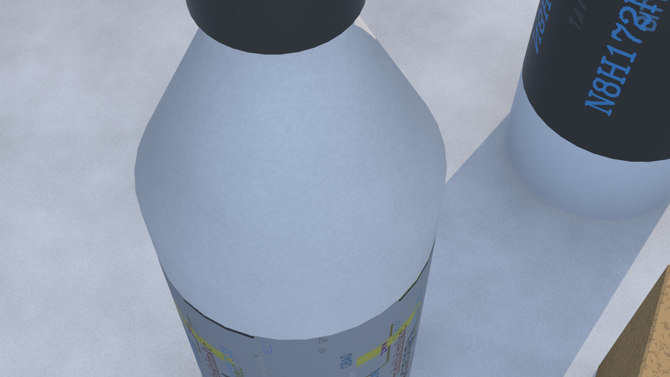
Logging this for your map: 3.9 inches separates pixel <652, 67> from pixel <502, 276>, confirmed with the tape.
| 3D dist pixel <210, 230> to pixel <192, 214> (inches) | 0.2 |
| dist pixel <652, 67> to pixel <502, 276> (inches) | 3.9 |
